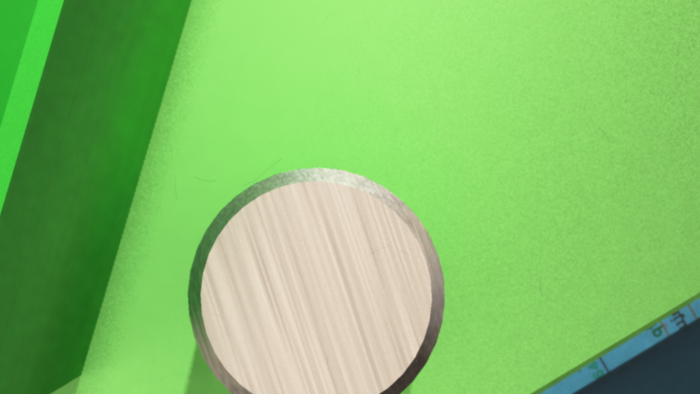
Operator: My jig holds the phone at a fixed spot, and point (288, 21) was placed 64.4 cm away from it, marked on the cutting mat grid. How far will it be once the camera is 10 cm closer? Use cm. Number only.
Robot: 54.4
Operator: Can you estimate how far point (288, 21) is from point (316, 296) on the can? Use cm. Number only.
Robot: 16.5
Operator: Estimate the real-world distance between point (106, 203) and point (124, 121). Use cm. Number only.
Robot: 3.3
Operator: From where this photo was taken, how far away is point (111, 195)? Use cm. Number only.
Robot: 57.7
